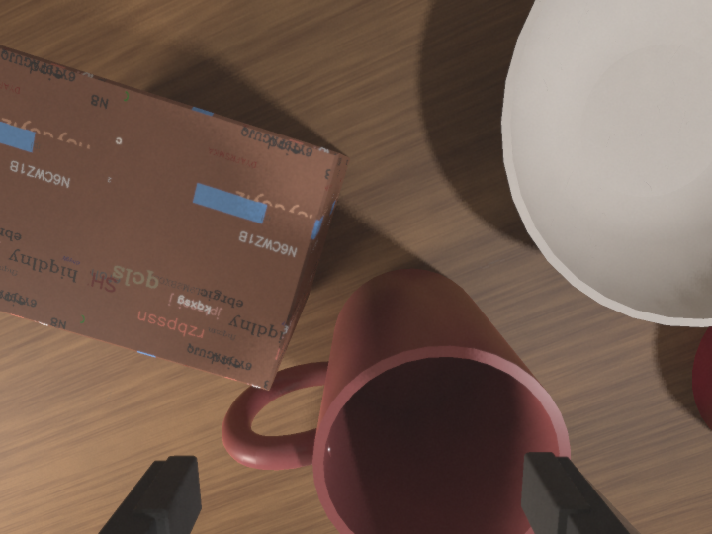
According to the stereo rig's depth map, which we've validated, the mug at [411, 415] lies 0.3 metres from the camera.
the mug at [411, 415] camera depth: 0.3 metres
